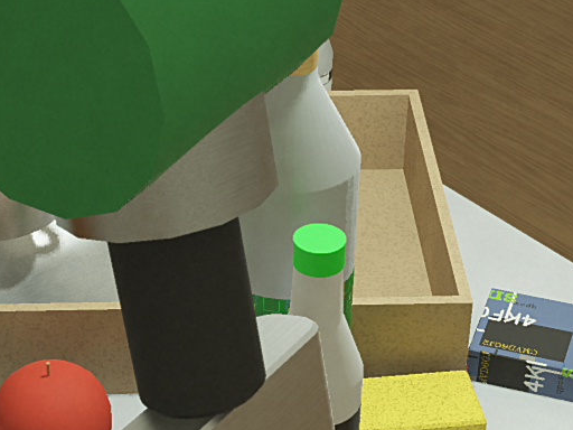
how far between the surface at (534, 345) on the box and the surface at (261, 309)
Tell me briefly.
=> roughly 259 mm
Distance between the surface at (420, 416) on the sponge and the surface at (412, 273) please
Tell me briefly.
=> Around 202 mm.
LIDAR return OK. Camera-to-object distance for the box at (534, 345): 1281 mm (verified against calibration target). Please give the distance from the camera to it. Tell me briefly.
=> According to the information above, 1281 mm.
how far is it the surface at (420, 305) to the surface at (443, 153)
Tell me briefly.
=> Straight line: 1646 mm.
